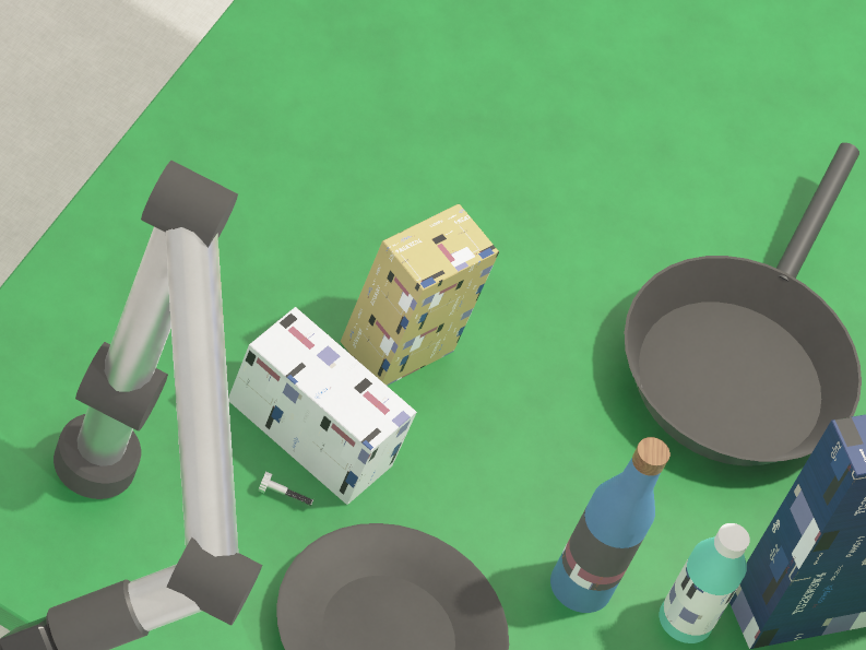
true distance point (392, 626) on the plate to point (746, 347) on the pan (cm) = 52
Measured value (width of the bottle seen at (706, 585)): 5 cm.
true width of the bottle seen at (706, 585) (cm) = 5
